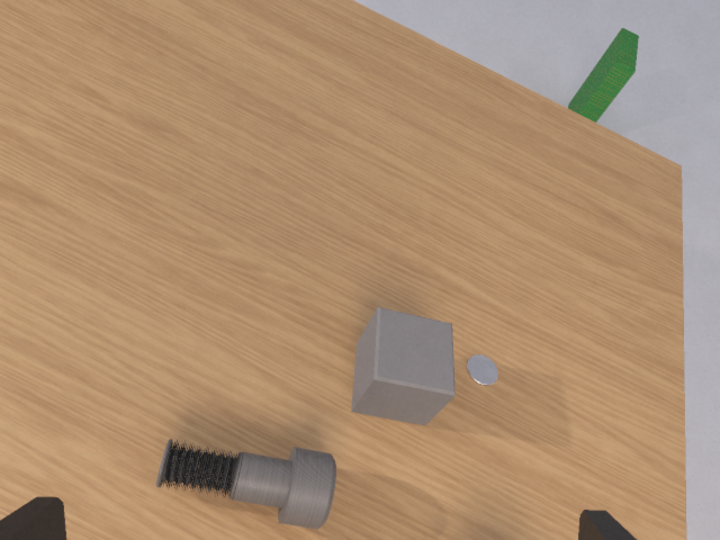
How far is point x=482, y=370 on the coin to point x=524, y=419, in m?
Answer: 0.034
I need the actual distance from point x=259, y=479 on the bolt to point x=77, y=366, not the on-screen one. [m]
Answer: 0.103
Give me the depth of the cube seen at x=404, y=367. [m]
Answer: 0.266
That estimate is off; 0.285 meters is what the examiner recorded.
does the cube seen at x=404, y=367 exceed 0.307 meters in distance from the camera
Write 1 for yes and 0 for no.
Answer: 0
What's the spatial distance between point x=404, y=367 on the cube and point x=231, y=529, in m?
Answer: 0.109
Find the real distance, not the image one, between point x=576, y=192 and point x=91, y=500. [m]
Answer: 0.422
